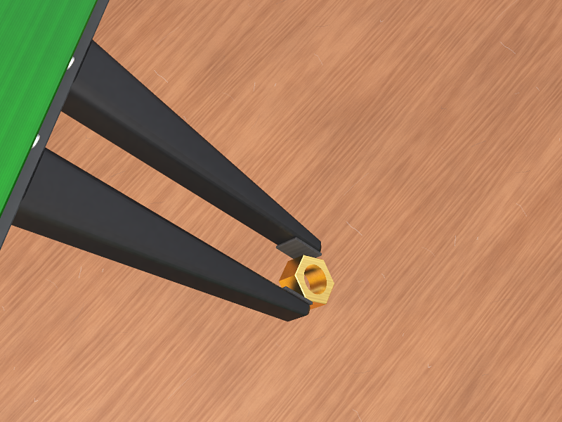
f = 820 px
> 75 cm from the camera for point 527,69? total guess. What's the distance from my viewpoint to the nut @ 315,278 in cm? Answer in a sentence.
It's roughly 34 cm from the lens.
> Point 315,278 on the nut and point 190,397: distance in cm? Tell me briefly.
Looks like 19 cm.
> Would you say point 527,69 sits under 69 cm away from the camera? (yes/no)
yes
